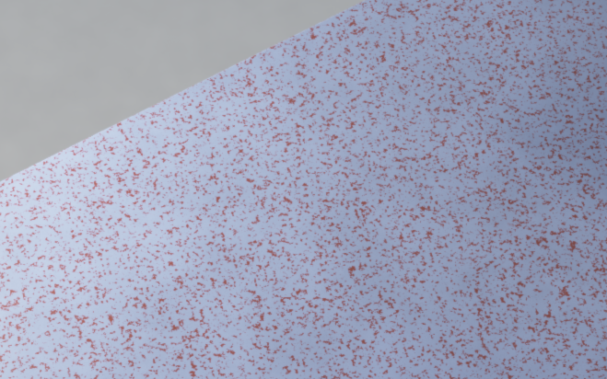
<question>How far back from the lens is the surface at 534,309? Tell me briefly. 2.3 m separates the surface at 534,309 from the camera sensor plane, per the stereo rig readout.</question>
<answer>The camera is separated from the surface at 534,309 by 2.3 m.</answer>
